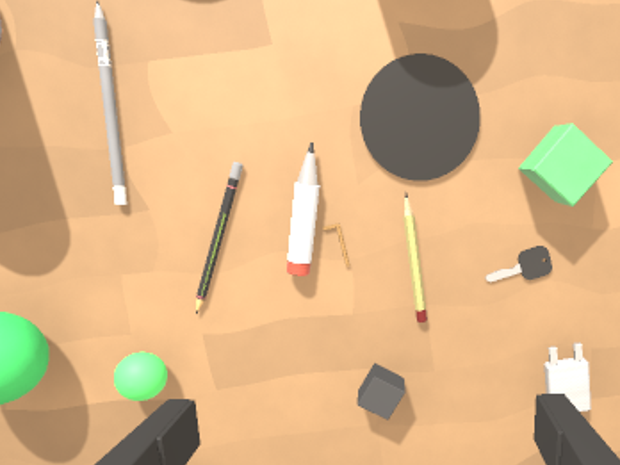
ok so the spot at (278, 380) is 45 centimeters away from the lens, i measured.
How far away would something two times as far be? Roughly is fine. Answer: 90 centimeters
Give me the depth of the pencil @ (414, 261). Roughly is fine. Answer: 41 centimeters
